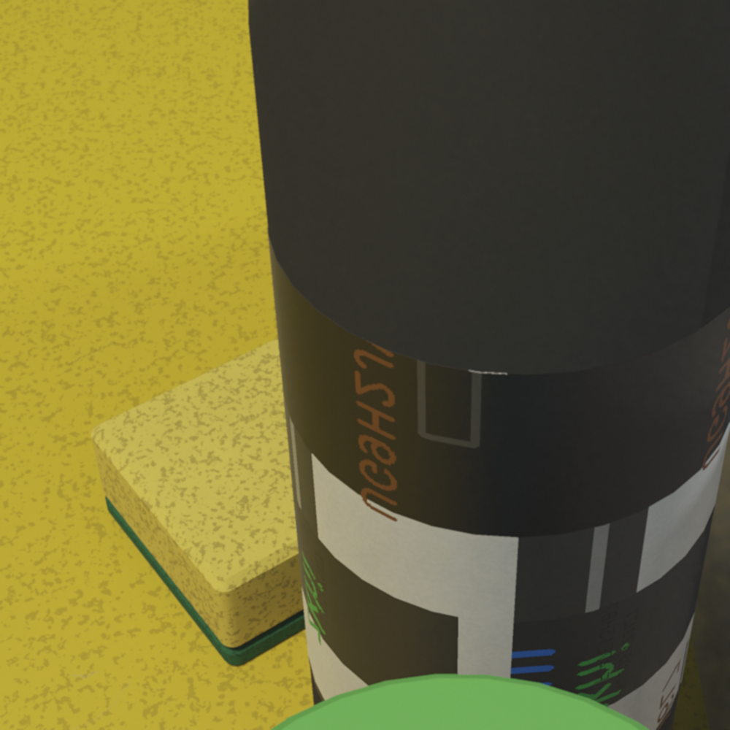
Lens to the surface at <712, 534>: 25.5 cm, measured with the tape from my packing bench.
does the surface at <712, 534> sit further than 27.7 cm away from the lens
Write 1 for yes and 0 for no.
0
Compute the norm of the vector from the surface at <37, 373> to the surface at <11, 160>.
8.1 cm
